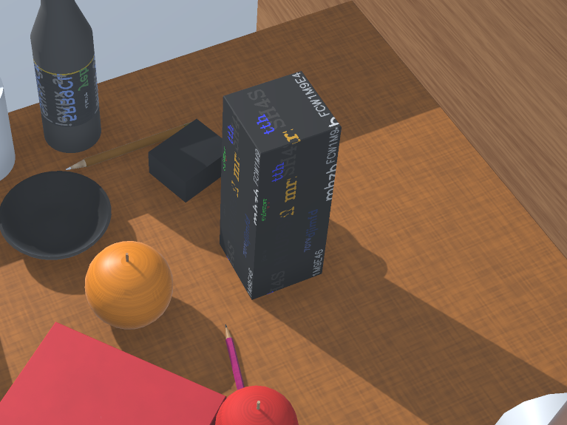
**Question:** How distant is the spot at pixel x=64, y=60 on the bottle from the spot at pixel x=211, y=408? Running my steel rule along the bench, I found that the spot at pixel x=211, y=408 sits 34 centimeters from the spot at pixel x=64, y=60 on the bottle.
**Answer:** 34 centimeters, as you mentioned.

